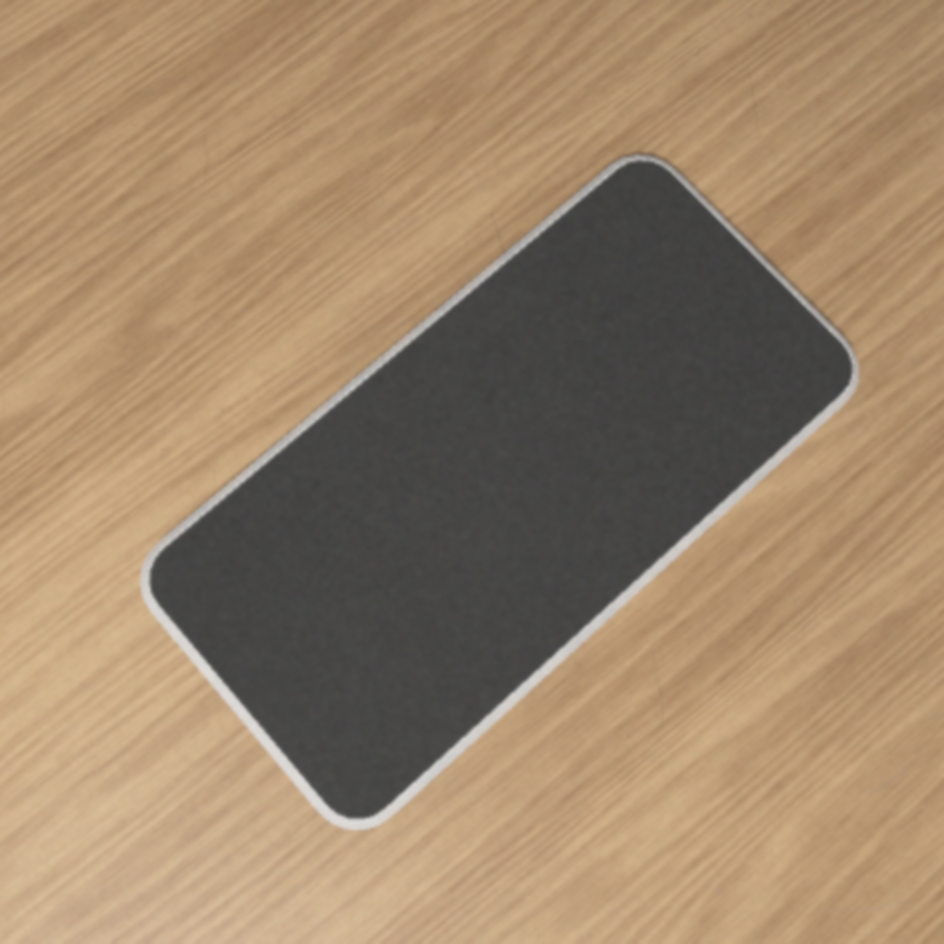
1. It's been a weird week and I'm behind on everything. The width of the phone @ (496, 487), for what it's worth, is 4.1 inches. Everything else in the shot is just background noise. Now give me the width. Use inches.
4.1 inches
